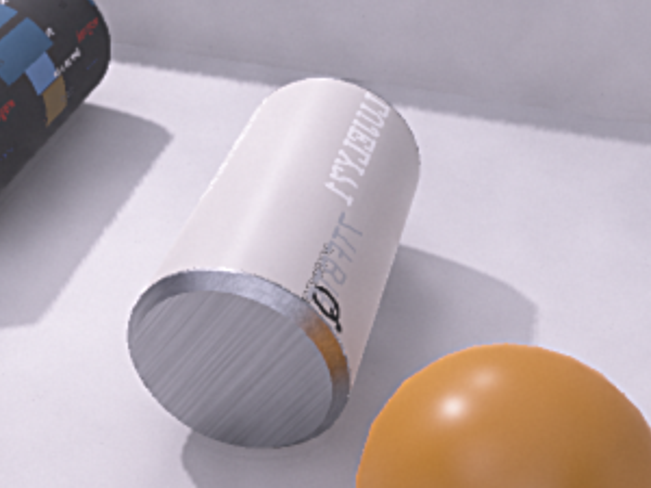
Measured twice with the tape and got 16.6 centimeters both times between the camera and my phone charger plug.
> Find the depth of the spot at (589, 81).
48.3 centimeters.
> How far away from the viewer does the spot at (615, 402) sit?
24.5 centimeters.
